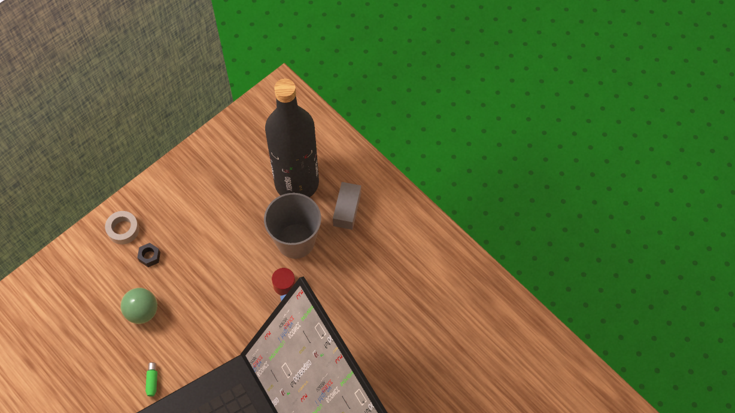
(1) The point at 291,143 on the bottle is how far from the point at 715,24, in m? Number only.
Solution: 1.6
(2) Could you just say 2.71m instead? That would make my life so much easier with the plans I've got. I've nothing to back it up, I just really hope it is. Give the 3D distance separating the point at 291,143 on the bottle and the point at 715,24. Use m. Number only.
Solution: 1.6
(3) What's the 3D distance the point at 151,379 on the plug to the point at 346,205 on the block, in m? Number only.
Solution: 0.42
